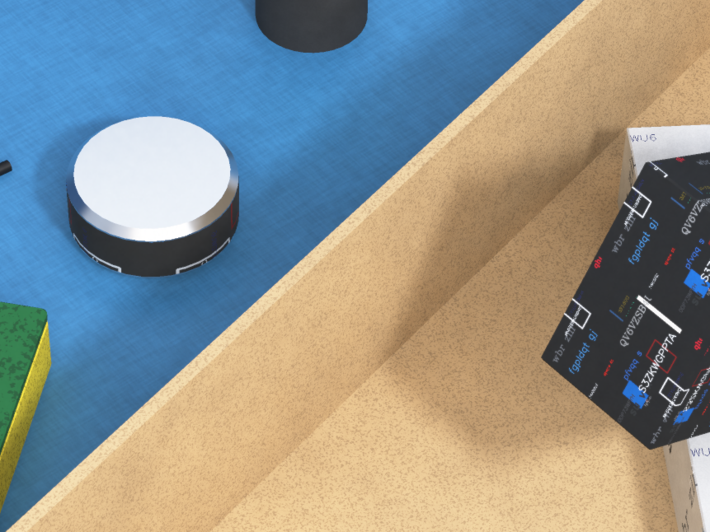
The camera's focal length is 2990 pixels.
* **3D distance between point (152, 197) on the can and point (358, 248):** 15 cm
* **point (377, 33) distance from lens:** 159 cm
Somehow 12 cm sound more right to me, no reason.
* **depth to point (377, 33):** 159 cm
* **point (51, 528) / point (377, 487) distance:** 20 cm
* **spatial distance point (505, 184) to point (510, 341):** 8 cm
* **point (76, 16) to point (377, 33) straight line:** 16 cm
